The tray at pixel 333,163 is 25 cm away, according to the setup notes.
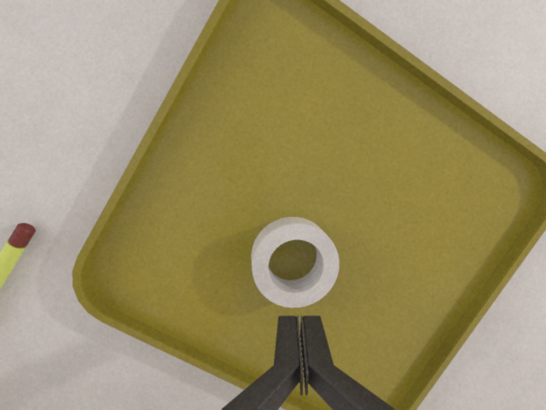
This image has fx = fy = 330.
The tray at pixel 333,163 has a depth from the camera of 25 cm.
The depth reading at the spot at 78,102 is 23.1 cm.
